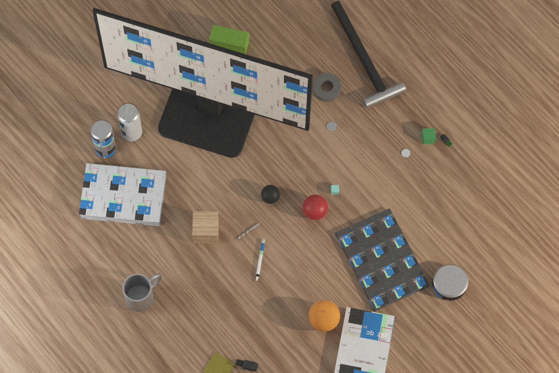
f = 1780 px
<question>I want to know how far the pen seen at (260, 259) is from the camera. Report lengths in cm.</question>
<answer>434</answer>
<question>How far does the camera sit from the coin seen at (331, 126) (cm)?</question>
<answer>447</answer>
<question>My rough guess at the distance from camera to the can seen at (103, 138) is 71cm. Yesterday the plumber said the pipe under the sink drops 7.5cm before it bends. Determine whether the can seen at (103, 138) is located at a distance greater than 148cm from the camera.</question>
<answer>Yes.</answer>
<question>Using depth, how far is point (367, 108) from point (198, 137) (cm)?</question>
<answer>43</answer>
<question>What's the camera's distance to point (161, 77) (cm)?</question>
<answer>431</answer>
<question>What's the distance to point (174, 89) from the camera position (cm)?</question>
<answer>449</answer>
